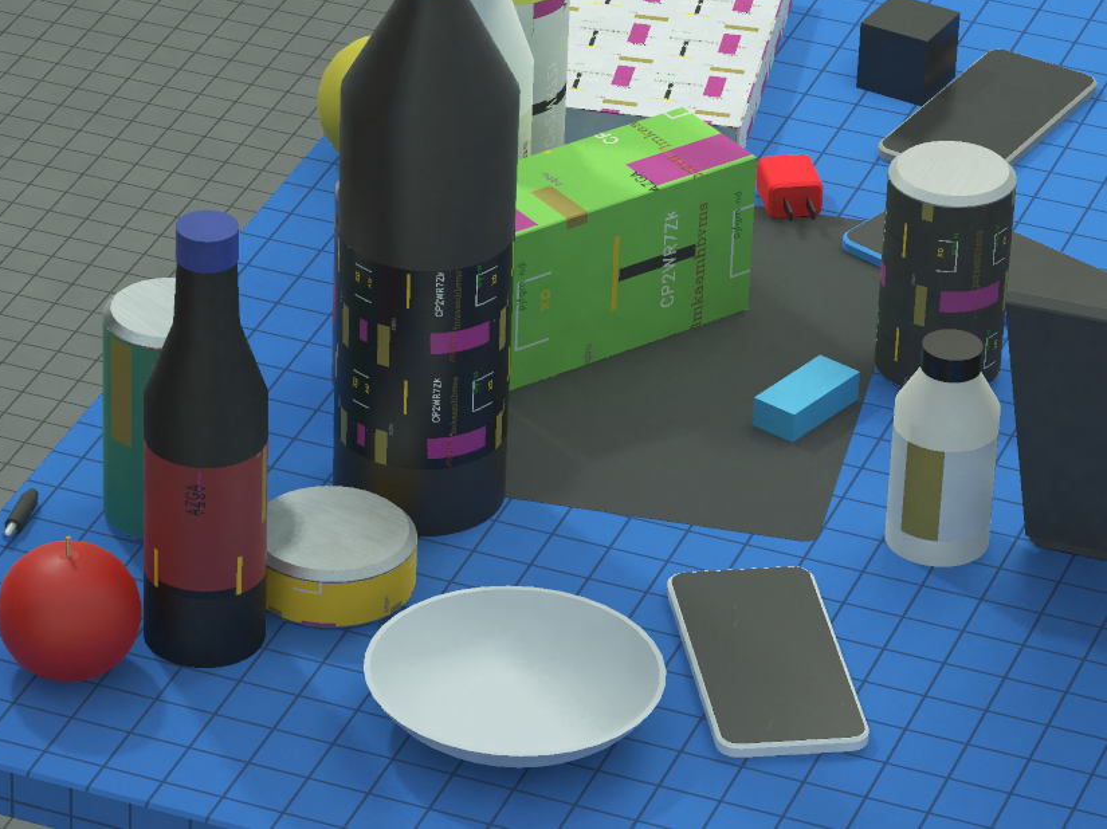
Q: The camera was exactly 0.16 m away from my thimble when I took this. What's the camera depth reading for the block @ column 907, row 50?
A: 3.37 m
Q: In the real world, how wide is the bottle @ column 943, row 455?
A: 0.05 m
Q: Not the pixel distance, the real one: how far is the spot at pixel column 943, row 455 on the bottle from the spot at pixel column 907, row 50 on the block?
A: 0.49 m
